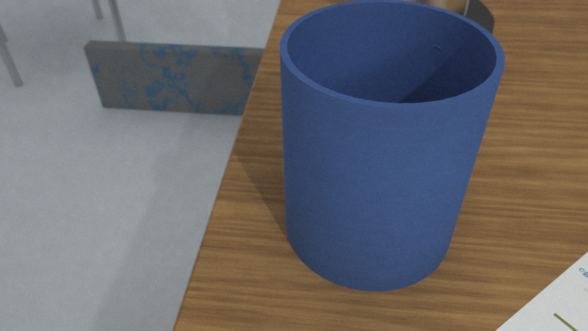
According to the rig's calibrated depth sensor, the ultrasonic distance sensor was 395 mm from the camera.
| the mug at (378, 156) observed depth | 178 mm. |
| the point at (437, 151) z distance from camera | 178 mm. |
